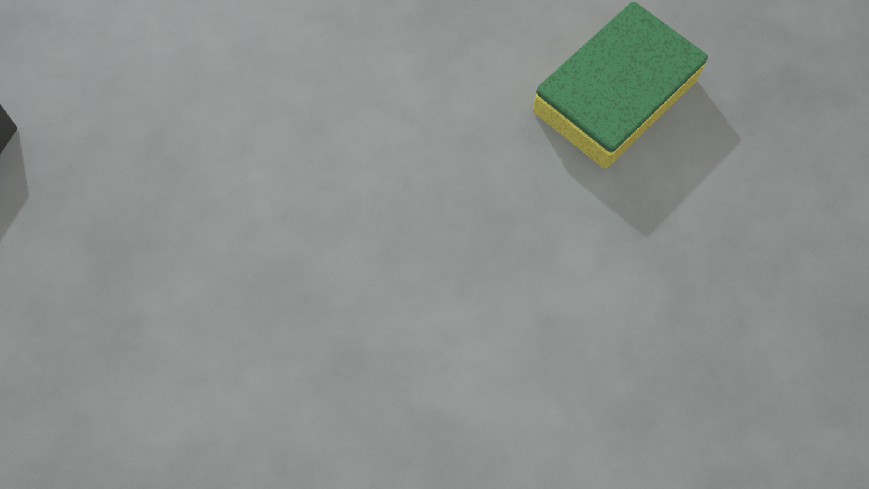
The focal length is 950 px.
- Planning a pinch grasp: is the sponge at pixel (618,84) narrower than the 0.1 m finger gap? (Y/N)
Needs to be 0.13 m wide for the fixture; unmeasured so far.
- Y.
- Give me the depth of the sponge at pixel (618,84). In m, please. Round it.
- 0.54 m.
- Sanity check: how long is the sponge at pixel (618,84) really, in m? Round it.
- 0.09 m.
